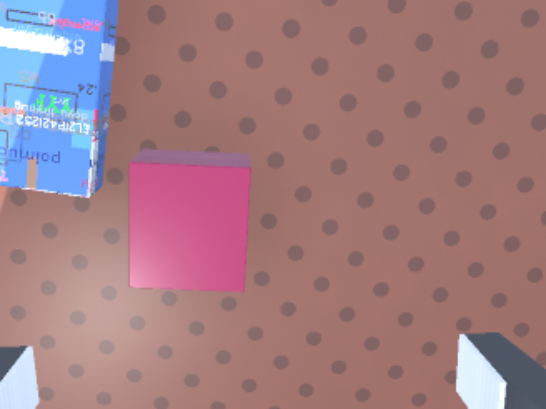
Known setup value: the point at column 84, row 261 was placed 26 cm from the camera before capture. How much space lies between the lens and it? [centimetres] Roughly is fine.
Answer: From what you told me, 26 cm.
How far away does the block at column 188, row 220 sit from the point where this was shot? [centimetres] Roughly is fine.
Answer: The depth is 22 cm.
